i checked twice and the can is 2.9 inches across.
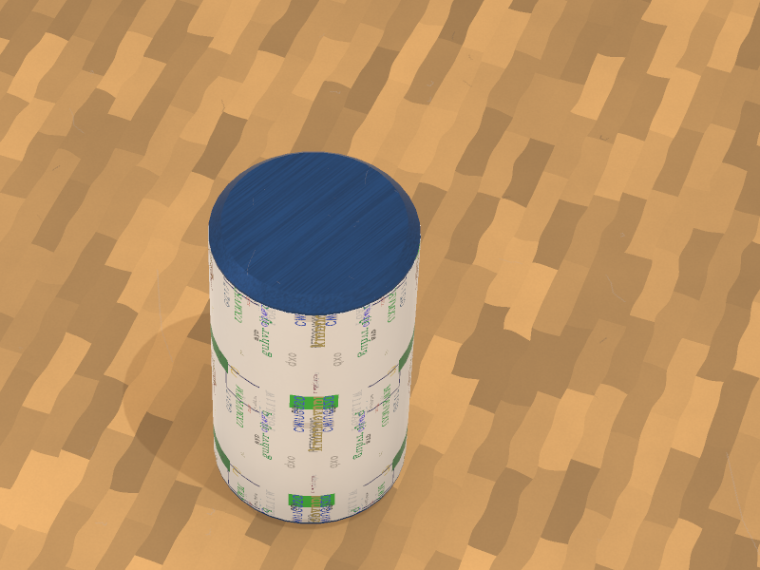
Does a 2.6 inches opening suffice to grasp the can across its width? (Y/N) N
